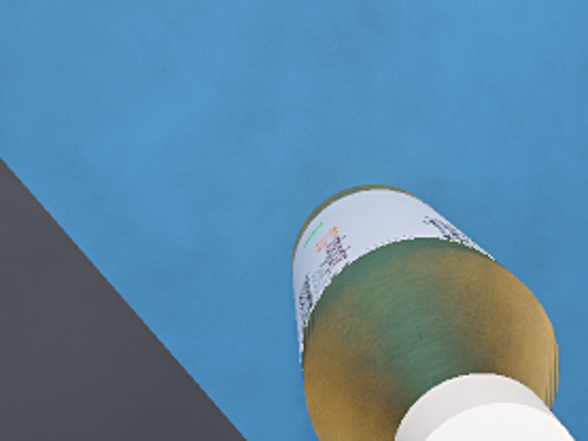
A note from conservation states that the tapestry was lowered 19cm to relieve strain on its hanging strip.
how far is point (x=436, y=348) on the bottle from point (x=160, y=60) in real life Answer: approx. 16.3cm
